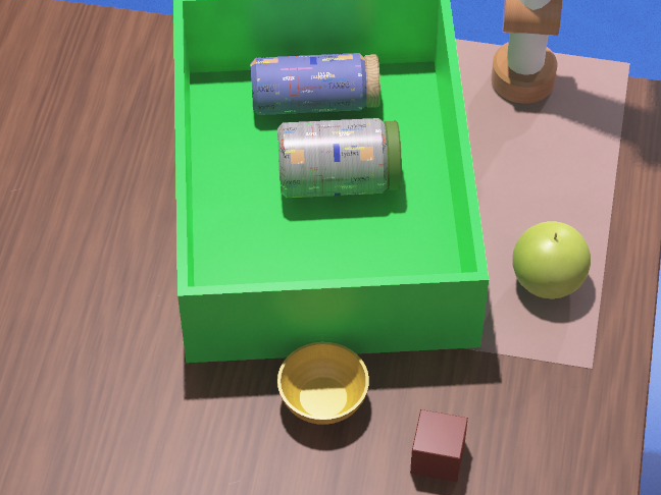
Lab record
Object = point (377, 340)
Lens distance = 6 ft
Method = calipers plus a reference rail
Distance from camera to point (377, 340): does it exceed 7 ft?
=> Nope
